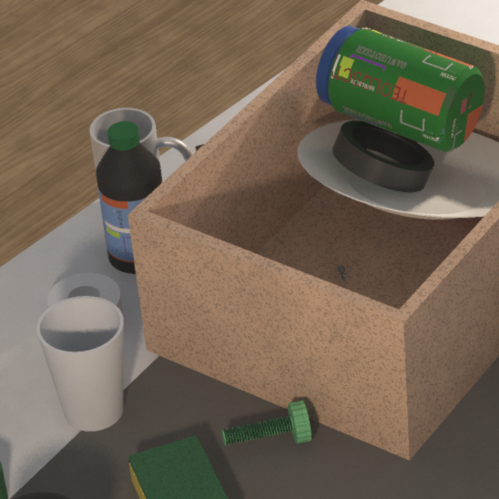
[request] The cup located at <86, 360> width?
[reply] 7 centimeters
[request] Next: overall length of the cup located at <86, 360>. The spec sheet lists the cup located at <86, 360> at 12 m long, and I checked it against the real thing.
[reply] I think there's been a mix-up: it looks like 12 centimeters, not 12 m.
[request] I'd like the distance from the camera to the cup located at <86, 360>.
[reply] 220 centimeters
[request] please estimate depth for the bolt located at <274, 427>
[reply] 224 centimeters
